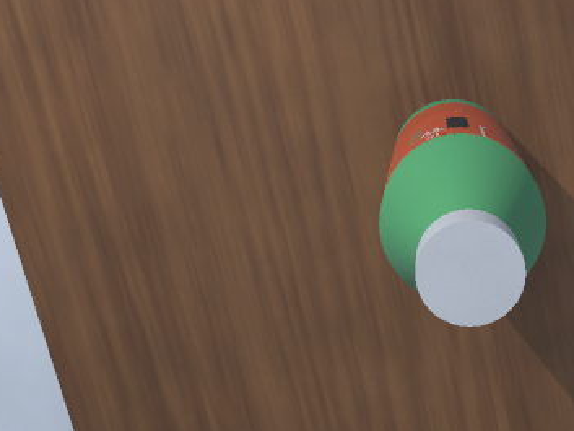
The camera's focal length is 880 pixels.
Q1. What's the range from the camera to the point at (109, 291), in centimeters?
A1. The point at (109, 291) sits about 44.6 cm away.

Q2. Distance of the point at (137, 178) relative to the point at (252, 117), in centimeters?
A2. It's about 6.2 cm.

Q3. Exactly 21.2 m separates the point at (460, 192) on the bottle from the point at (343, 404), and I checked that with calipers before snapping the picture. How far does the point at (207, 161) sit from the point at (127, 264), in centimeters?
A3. Estimated: 6.4 cm.

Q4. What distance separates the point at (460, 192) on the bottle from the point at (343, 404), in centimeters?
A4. It looks closer to 21.2 cm, so I'd double-check that 21.2 m.

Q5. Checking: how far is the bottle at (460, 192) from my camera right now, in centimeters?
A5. The bottle at (460, 192) sits about 25.7 cm away.

